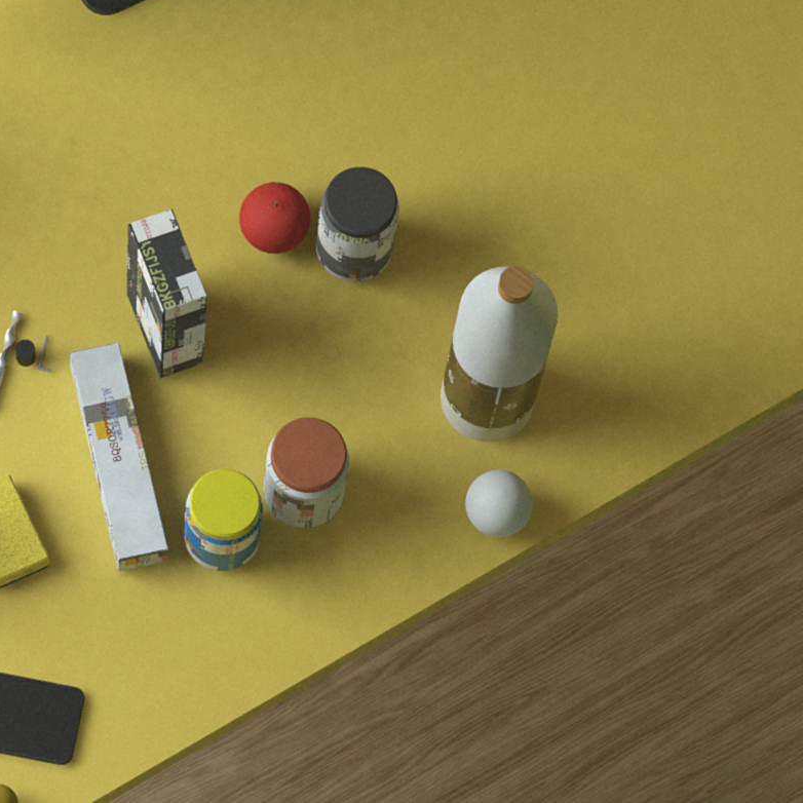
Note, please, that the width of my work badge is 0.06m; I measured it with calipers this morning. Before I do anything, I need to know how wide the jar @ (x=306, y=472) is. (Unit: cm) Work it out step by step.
Distance ≈ 411.4 cm
Opposite edges: (266, 465), (346, 479)
Apparent size = √((346 − 266)² + (479 − 465)²) = 81 px
Focal length ≈ 4540 px
Real size = distance × apparent size / focal length = 411.4 × 81 / 4540 = 7.3 cm
